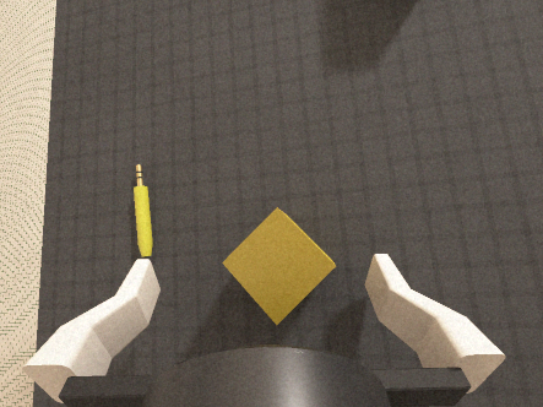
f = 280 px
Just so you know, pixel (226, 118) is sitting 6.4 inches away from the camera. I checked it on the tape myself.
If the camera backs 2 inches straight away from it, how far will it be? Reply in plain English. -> That comes to 8.4 inches.
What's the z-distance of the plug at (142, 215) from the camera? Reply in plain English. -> Depth: 6.1 inches.
